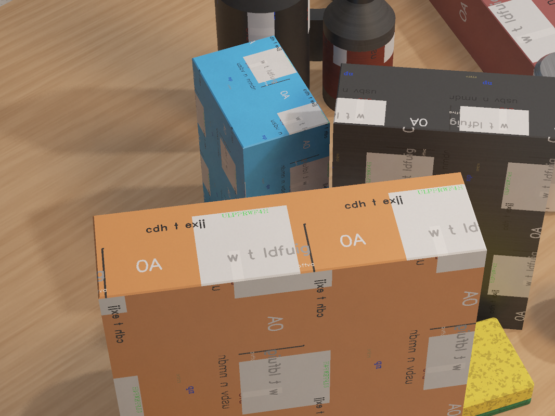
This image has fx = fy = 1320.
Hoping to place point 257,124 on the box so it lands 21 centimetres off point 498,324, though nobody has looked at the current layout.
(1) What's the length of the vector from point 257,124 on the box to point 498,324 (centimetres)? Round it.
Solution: 23
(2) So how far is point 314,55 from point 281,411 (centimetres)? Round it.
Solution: 51
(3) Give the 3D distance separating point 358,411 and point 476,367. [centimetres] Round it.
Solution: 20
